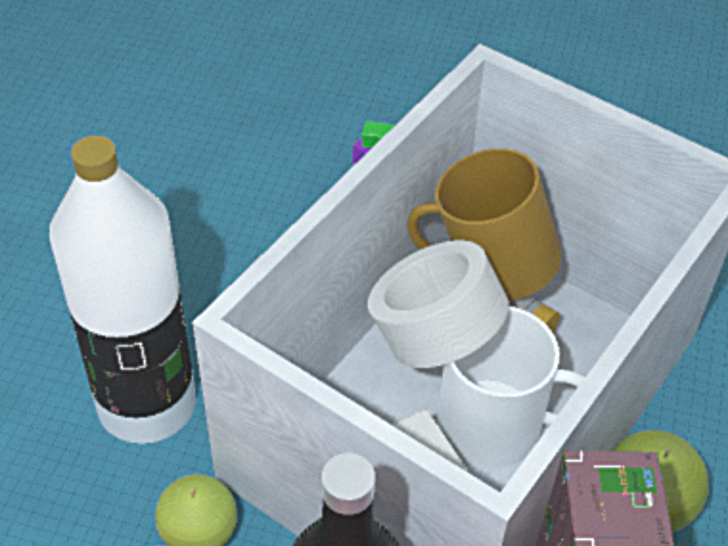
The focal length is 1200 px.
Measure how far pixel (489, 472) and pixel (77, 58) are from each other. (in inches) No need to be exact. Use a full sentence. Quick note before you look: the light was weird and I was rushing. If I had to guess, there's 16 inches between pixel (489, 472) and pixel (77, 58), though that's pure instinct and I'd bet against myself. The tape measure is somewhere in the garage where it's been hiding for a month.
Measured in 3D, the distance from pixel (489, 472) to pixel (77, 58) is 27 inches.
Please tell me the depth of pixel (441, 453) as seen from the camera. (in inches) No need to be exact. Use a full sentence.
Seen from the camera, pixel (441, 453) lies at a depth of 38 inches.
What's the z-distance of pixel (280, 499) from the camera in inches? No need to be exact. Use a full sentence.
Measured from the camera, pixel (280, 499) is 38 inches away.
